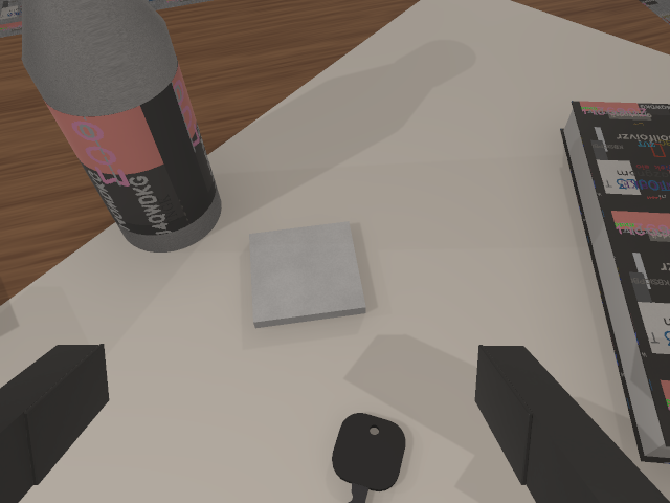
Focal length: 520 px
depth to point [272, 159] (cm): 31
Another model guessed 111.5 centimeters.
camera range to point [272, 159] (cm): 31
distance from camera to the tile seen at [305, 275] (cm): 25.3
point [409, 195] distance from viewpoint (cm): 29
